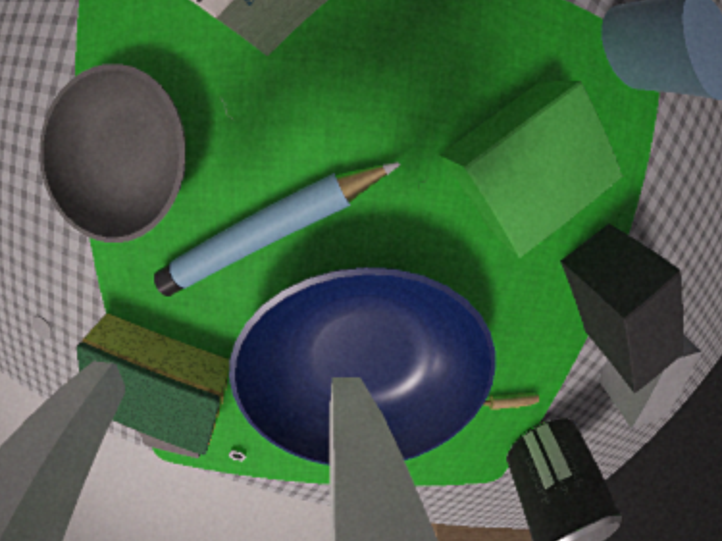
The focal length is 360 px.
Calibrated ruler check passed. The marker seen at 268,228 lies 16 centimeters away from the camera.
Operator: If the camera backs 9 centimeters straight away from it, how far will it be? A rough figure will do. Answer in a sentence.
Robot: That would be 25 centimeters.
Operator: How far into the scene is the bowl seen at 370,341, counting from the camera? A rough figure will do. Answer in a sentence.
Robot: The camera is 21 centimeters from the bowl seen at 370,341.
